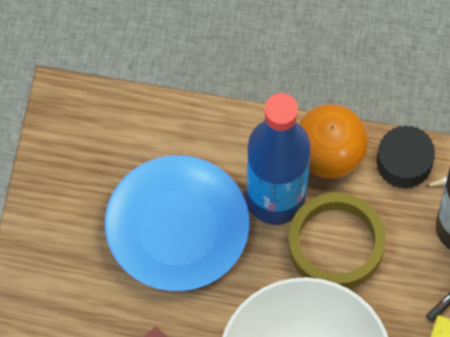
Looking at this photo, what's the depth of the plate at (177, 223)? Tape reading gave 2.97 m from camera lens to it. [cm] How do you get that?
Depth = 297.0 cm (your figure)
Answer: 297.0 cm
